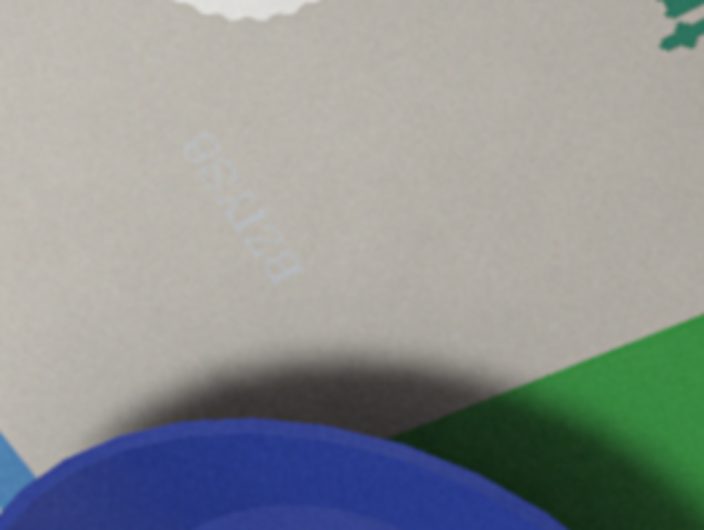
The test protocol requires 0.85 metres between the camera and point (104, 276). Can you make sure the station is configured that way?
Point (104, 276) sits 0.255 metres from the camera.
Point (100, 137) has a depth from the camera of 0.242 metres.
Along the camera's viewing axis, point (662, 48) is 0.216 metres out.
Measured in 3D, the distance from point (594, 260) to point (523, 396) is 0.03 metres.
